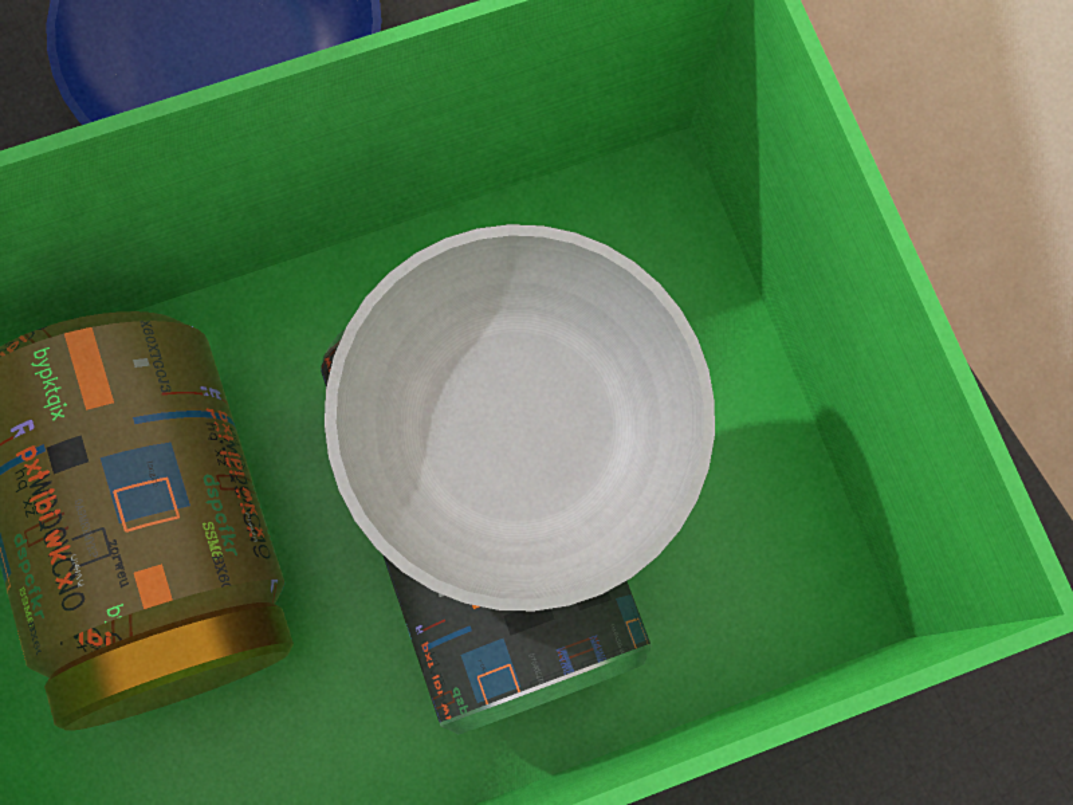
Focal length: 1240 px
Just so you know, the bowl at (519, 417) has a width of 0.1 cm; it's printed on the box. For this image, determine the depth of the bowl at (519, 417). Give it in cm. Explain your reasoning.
0.1 cm can't be right, so I'll go by the picture.
Actual size ≈ 10.1 cm
Endpoints: (325, 417), (714, 417)
Size in pixels = 714 − 325 = 389 px
Depth = focal length × actual size / size in pixels = 1240 × 10.1 / 389 = 32.2 cm
